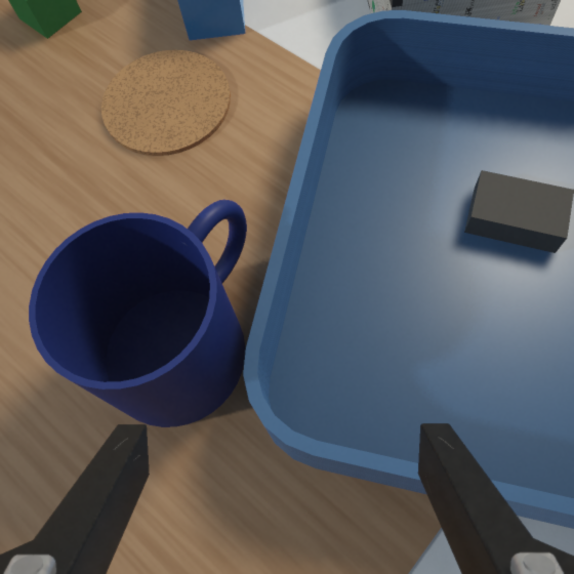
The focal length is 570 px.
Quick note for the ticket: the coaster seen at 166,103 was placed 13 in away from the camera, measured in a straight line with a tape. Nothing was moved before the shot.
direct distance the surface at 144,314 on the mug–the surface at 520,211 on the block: 7 in.
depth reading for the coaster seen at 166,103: 13 in.
